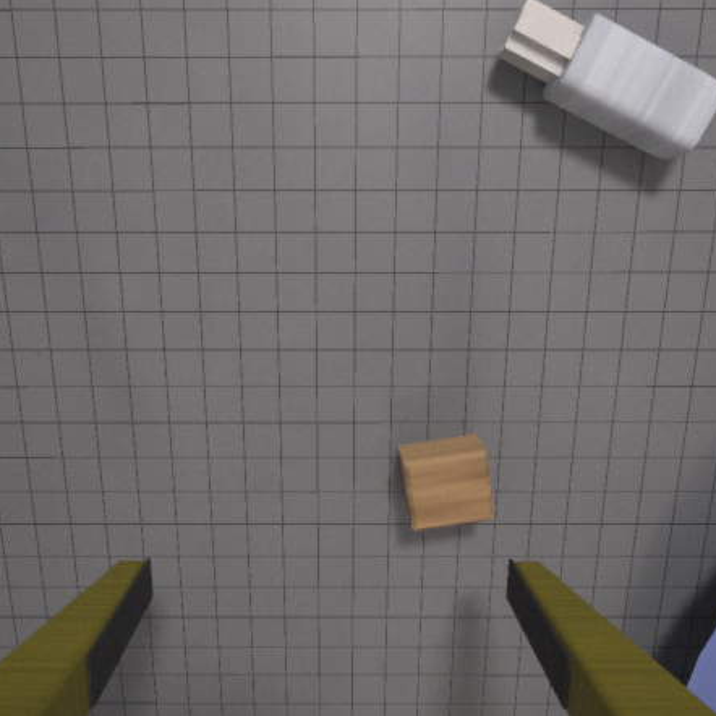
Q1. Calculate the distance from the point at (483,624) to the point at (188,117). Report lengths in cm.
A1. About 17.1 cm.

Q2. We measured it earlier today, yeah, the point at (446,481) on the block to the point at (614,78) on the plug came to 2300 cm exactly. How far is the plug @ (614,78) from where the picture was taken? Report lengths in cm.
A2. About 13.3 cm.

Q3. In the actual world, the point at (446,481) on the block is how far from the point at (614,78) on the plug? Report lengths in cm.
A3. About 10.5 cm, going by the photo. Is 2300 cm a typo?

